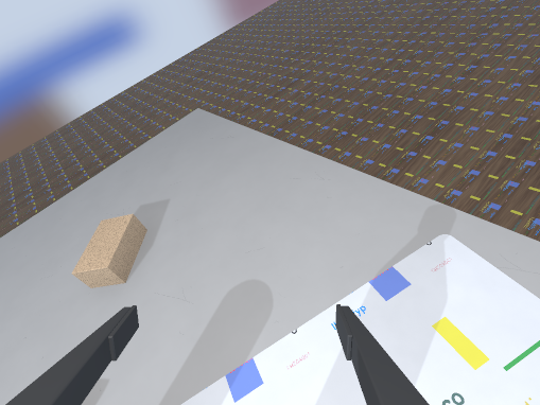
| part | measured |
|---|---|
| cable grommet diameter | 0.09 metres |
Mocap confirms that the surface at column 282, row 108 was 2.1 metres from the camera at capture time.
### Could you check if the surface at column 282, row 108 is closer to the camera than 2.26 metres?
Yes.

